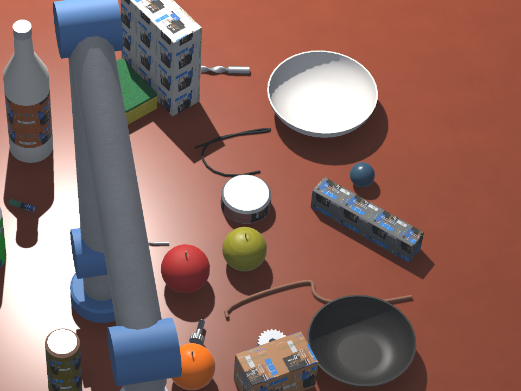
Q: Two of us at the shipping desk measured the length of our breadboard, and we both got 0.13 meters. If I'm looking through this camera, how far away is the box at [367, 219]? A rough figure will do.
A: 3 meters
